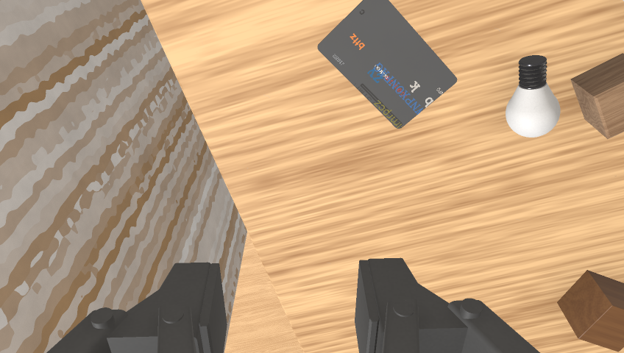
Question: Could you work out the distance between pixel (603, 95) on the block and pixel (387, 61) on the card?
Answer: Straight line: 13.6 cm.

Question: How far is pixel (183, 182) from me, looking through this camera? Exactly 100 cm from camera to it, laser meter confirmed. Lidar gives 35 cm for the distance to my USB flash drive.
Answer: It's 100 cm, as stated.

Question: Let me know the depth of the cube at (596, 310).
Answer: That's 40 cm.

